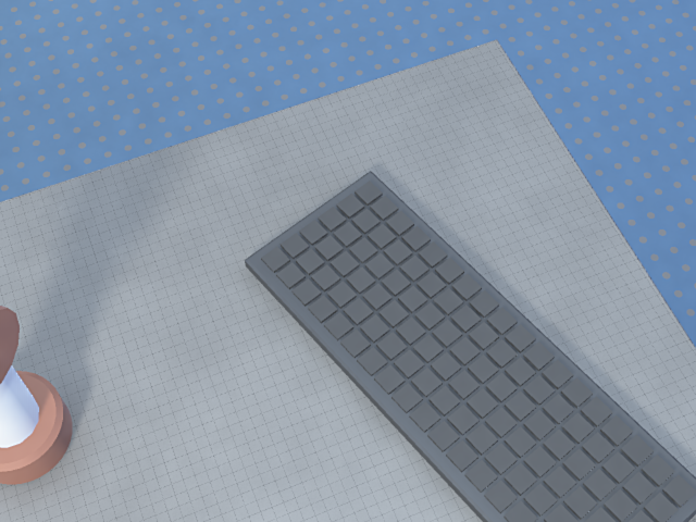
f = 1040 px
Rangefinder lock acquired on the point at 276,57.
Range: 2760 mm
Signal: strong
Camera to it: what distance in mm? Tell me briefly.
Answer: 2760 mm from the camera.
